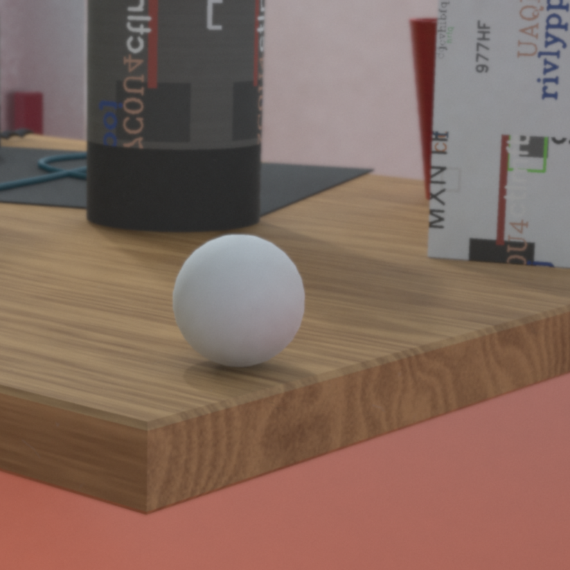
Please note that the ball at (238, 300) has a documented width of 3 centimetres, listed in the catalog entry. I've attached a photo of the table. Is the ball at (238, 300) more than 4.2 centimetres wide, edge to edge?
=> No
